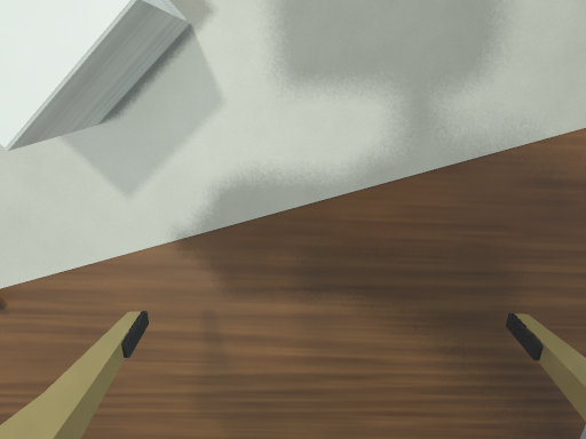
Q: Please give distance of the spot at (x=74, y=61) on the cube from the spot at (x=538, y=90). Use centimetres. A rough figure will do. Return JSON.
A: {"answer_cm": 14}
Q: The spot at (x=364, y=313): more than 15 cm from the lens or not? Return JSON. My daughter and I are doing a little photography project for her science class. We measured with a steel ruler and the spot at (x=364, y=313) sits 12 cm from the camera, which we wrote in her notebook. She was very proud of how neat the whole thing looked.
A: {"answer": false}
